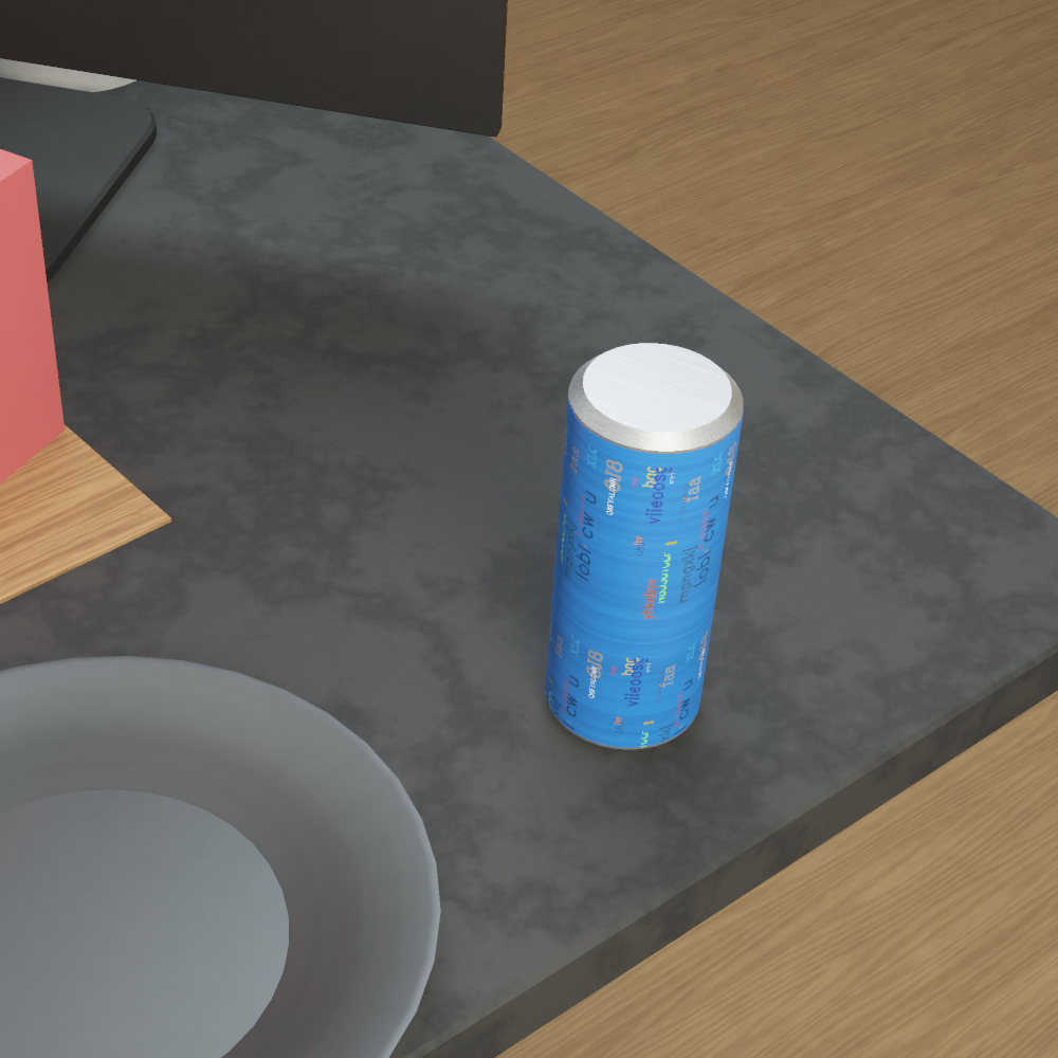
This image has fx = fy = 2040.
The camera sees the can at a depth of 62 centimeters.
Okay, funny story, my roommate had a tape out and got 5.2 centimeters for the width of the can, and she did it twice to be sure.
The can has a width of 5.2 centimeters.
